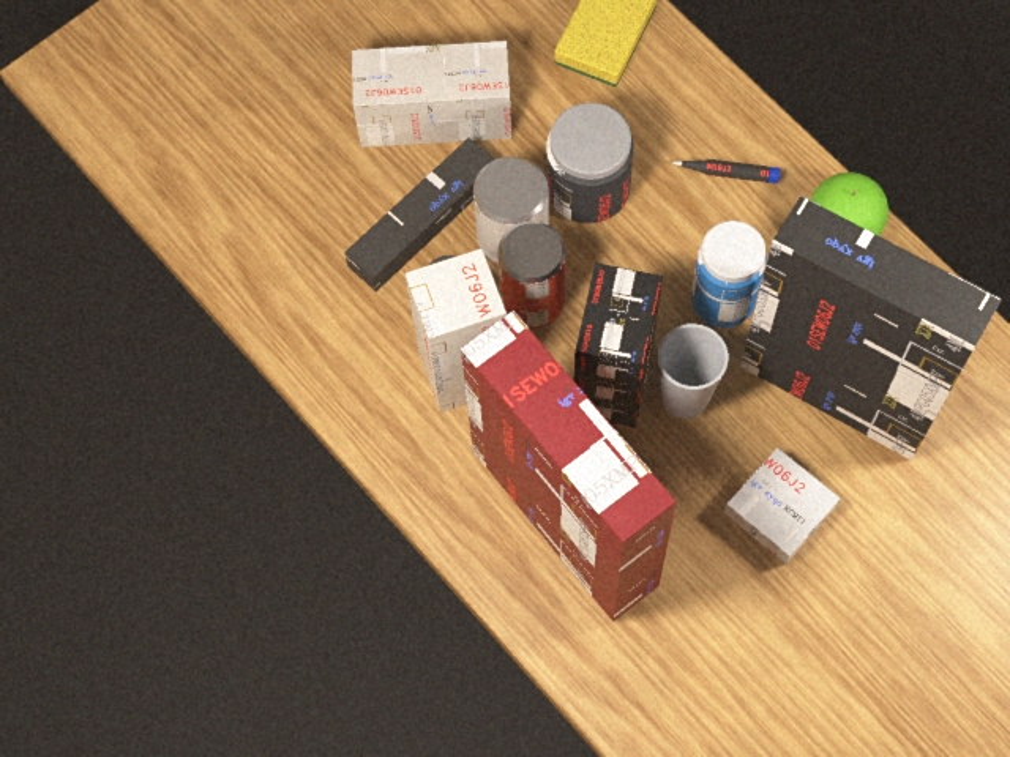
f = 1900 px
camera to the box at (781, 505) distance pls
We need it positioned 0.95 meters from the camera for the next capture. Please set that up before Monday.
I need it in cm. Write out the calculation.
True size: about 8.0 cm
Edges: (749, 478), (814, 532)
Size in the image = sqrt((814 - 749)^2 + (532 - 478)^2) = 85 px
Depth = focal length * true size / size in the image = 1900 * 8.0 / 85 = 178.8 cm
